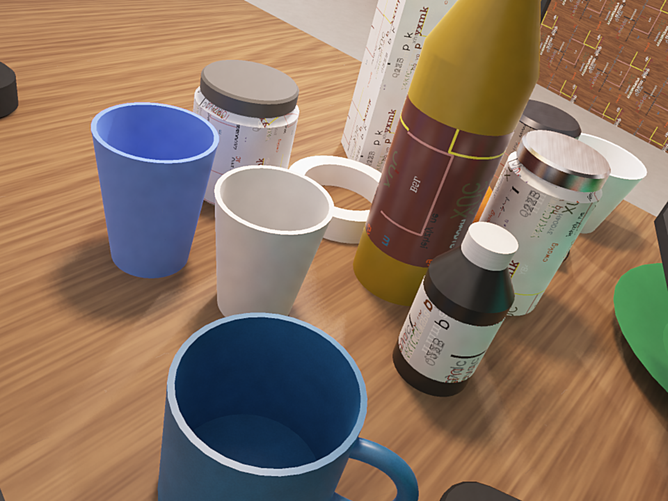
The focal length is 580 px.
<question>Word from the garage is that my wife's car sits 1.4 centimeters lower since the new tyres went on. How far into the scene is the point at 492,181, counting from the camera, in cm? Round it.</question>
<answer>53 centimeters</answer>
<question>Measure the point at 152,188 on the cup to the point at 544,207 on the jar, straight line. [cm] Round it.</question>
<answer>26 centimeters</answer>
